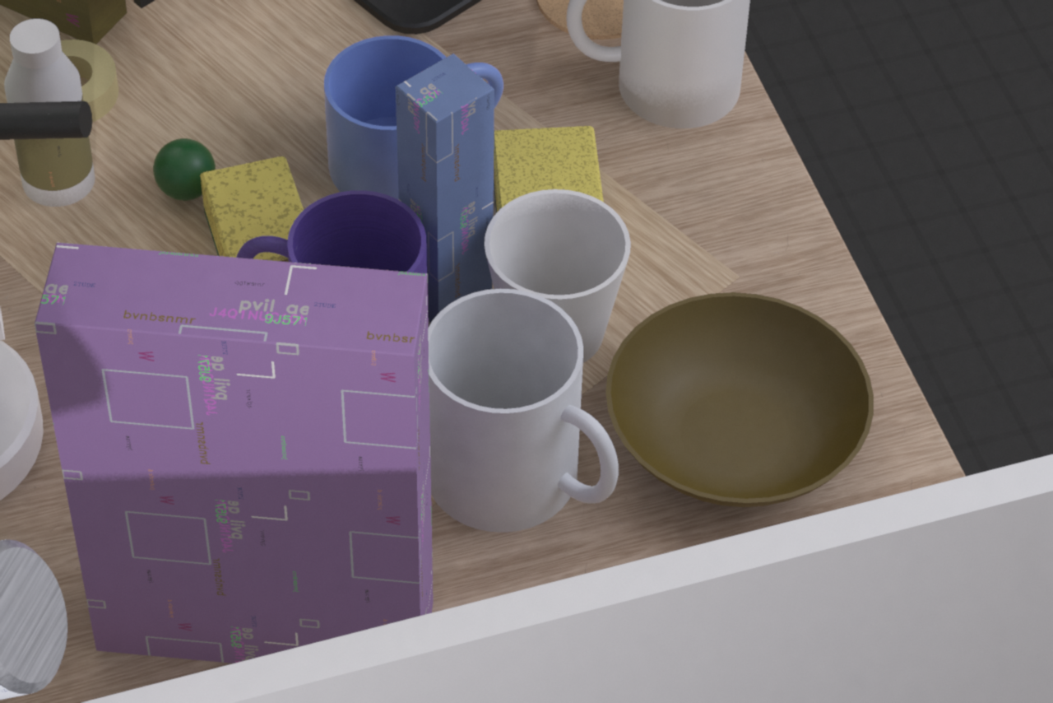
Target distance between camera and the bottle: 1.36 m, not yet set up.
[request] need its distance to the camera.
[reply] 1.7 m.
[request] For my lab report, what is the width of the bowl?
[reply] 0.16 m.
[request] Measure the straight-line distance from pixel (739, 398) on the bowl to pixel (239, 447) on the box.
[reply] 0.39 m.
